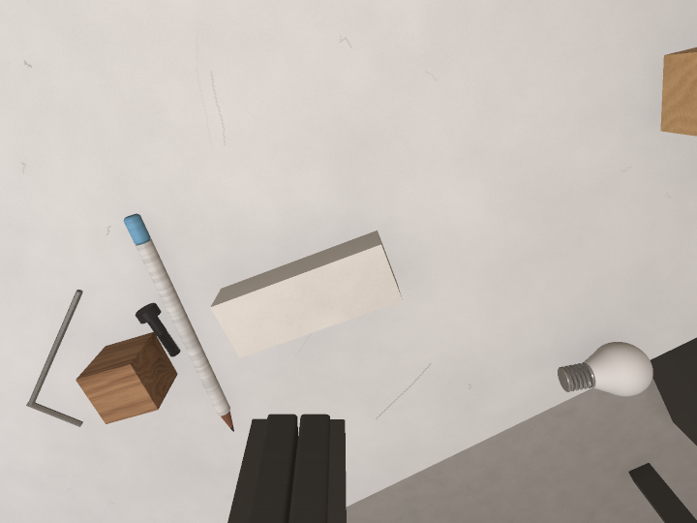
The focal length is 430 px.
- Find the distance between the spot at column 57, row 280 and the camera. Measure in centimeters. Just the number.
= 22.1
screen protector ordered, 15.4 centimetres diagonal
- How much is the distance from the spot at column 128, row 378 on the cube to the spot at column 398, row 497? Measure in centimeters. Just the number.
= 140.2
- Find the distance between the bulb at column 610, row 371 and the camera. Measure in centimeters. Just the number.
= 22.4
